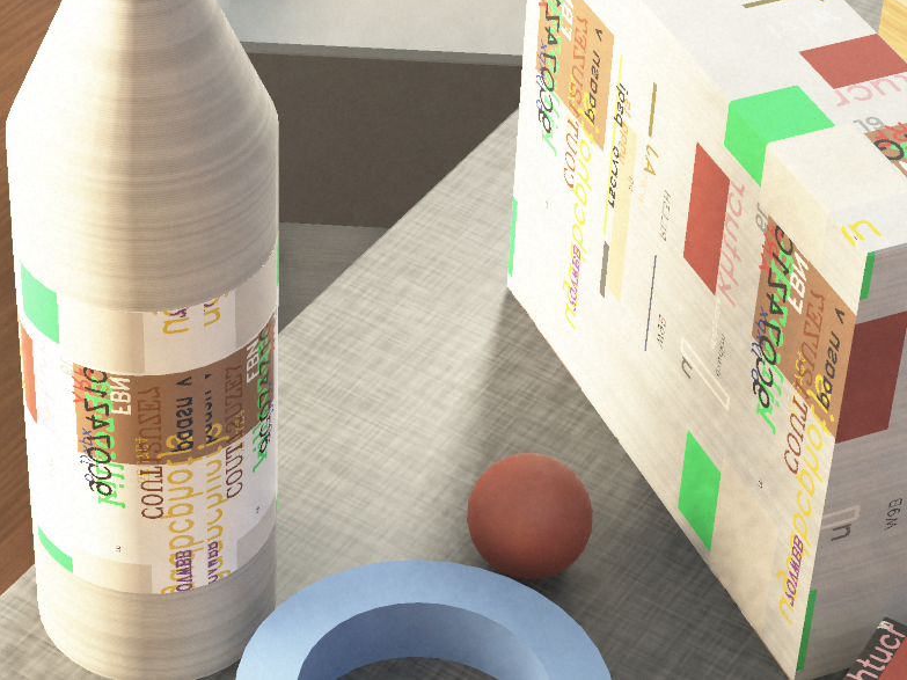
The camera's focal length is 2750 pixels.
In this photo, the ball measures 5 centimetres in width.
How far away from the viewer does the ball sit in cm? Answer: Around 109.5 centimeters.
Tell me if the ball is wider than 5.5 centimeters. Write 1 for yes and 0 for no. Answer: 0
